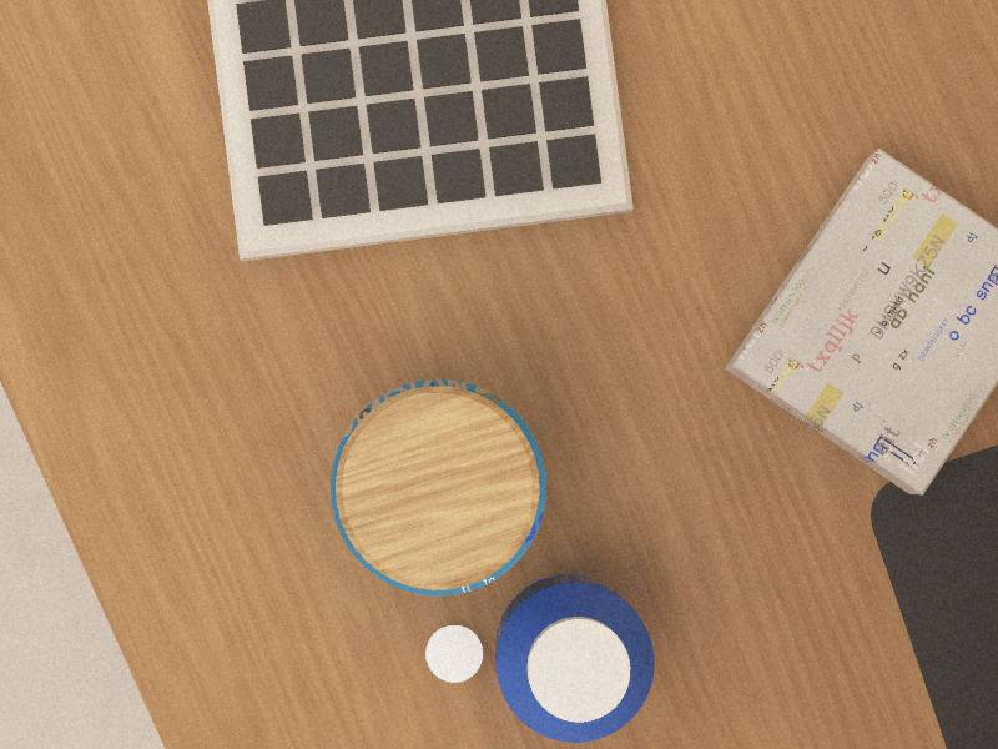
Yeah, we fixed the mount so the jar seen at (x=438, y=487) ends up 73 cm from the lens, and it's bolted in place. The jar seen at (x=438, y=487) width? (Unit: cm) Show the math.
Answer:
Depth ≈ 73.0 cm (your figure)
Endpoints: (331, 488), (545, 488)
Size in the image = 545 - 331 = 214 px
Focal length ≈ 2580 px
Physical size = depth × size in the image / focal length = 73.0 × 214 / 2580 = 6.1 cm
